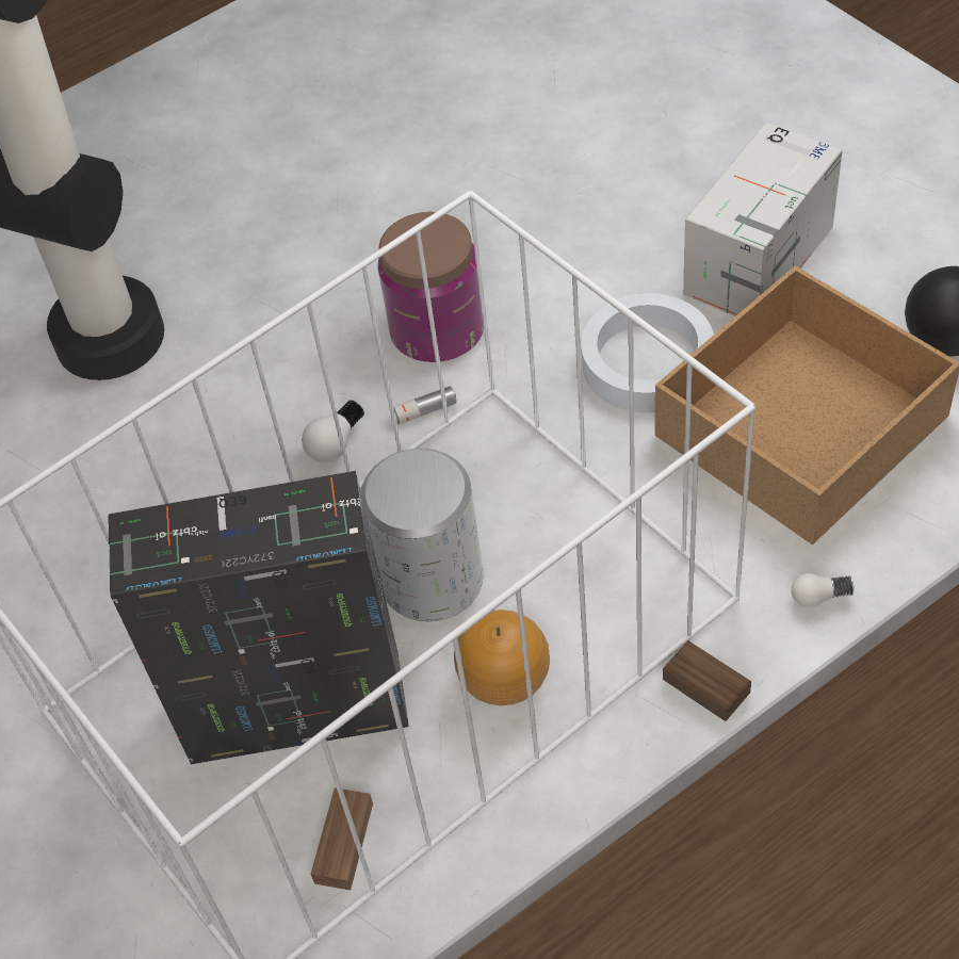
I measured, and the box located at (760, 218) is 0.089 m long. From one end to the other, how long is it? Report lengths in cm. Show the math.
Real size ≈ 8.9 cm (from the question)
No estimate is needed, so the answer is 8.9 cm.
